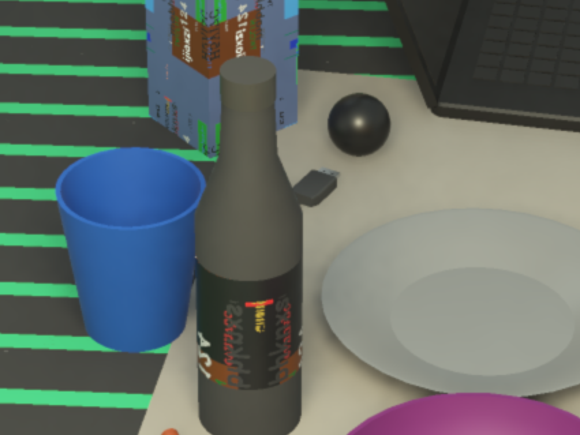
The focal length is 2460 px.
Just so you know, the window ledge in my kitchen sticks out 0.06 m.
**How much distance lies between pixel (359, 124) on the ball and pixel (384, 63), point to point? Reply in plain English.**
I get 0.14 m.

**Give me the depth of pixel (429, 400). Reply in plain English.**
Its depth is about 1.36 m.

